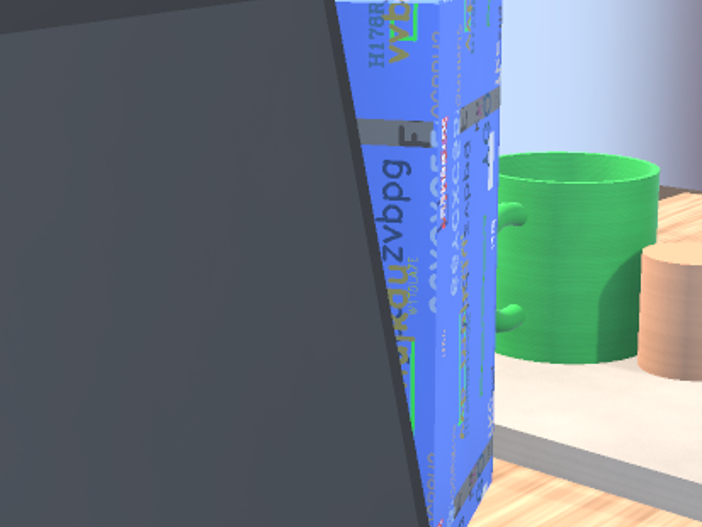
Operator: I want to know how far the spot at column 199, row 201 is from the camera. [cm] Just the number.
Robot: 34.3
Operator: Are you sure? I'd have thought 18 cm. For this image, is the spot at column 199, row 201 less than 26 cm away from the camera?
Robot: No.
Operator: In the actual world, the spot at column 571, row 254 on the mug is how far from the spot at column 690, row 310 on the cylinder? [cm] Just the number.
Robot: 5.6
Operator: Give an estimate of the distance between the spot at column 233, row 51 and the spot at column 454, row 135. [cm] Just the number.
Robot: 11
